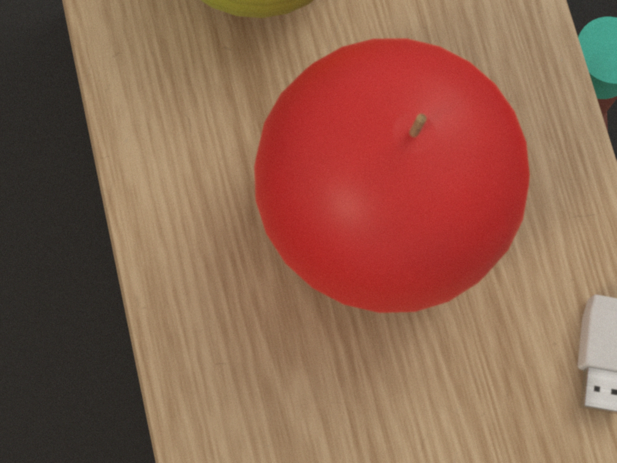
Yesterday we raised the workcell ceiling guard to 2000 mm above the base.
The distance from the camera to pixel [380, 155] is 316 mm.
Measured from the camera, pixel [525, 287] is 384 mm away.
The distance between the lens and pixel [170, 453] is 359 mm.
